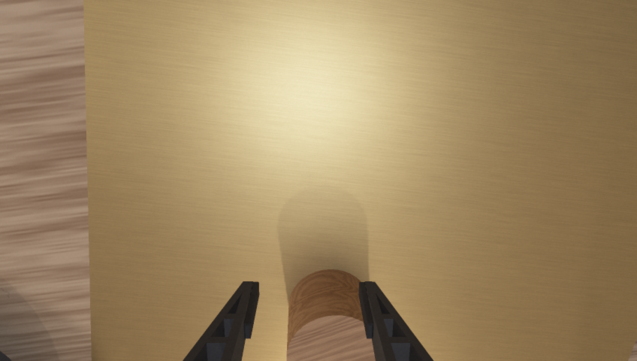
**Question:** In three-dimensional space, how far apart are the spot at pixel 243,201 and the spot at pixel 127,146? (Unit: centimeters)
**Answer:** ~6cm

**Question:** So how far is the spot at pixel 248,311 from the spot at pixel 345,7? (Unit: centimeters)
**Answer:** ~14cm

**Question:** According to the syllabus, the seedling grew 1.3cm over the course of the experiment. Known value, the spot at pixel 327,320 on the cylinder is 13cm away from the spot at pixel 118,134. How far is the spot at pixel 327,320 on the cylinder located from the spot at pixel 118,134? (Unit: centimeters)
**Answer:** 13cm

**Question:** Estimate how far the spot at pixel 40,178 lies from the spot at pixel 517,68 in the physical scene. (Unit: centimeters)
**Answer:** ~24cm

